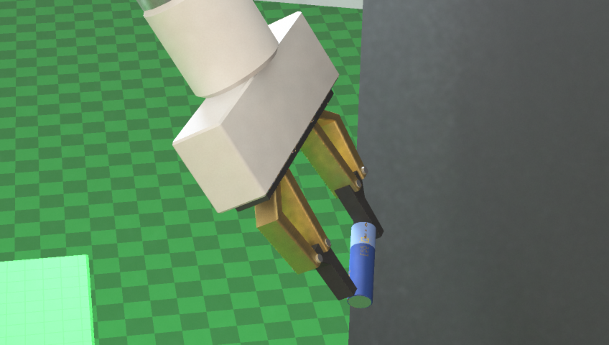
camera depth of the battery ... 77.4 cm
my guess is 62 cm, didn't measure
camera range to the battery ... 77.4 cm
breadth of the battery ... 1.4 cm
